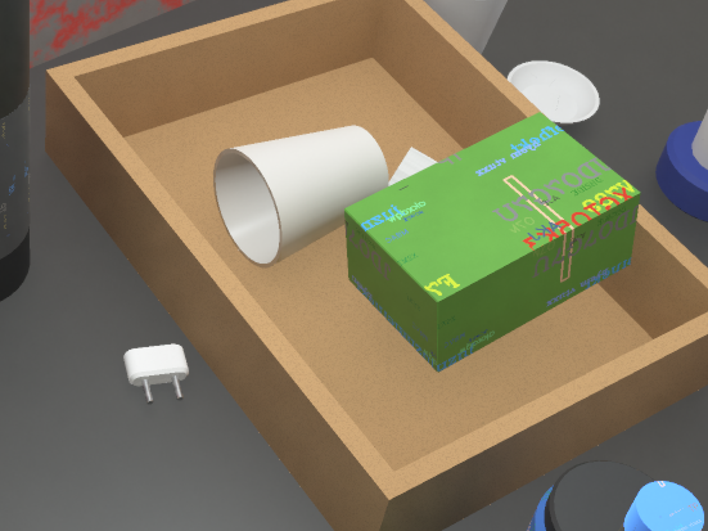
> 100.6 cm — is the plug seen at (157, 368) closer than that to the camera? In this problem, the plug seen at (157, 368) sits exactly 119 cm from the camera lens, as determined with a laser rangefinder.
No.
